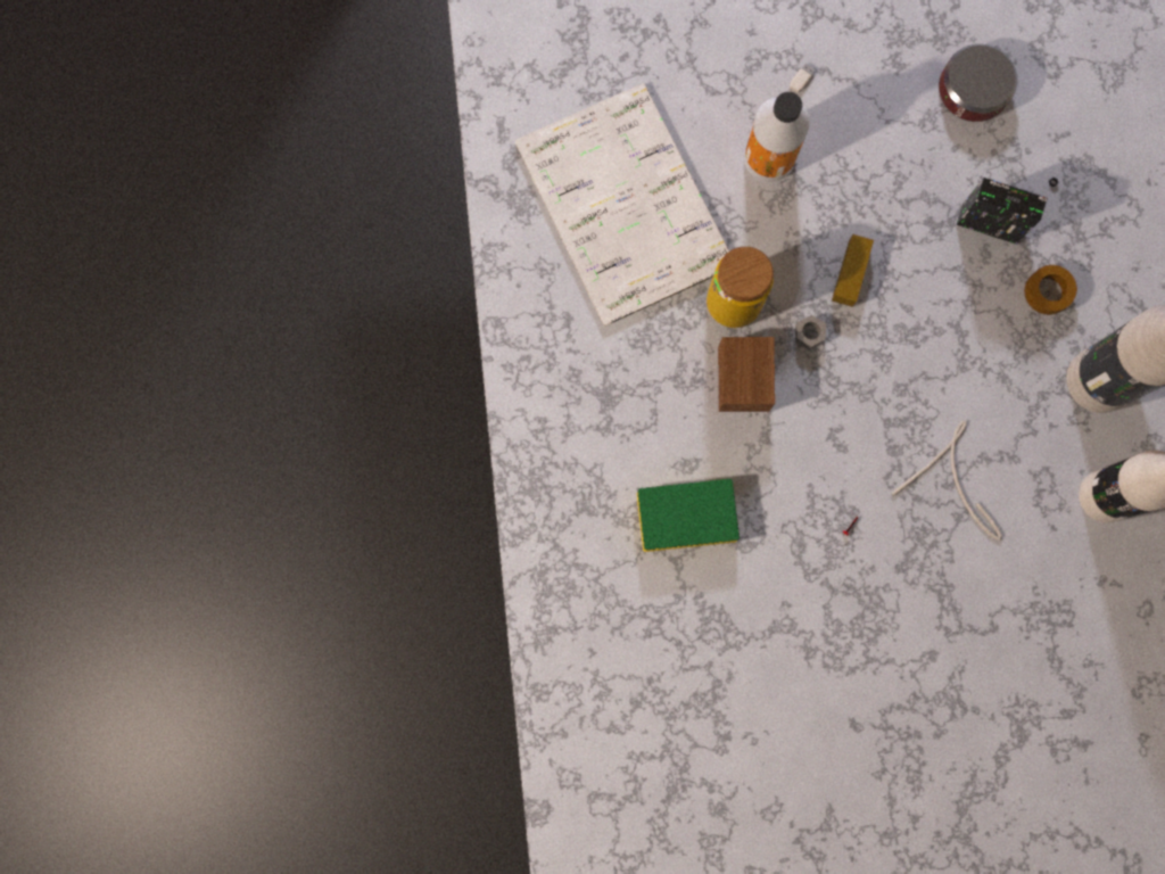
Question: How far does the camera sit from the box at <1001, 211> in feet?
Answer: around 4.9 feet

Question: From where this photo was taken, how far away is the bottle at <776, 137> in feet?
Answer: around 4.8 feet

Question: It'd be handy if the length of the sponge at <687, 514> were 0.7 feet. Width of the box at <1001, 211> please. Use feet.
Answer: around 0.3 feet

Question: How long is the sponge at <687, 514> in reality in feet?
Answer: around 0.3 feet

